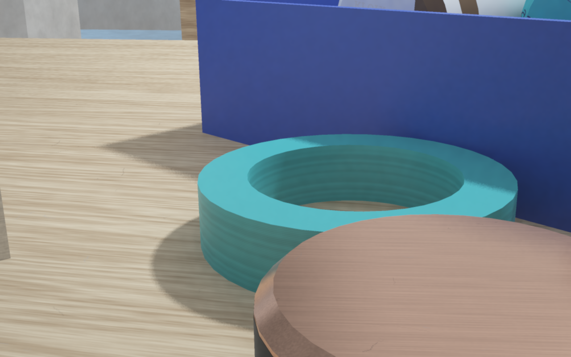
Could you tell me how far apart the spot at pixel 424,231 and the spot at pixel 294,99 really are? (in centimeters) 18.5 cm
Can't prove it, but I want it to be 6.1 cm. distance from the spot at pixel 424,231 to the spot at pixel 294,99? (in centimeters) 18.5 cm
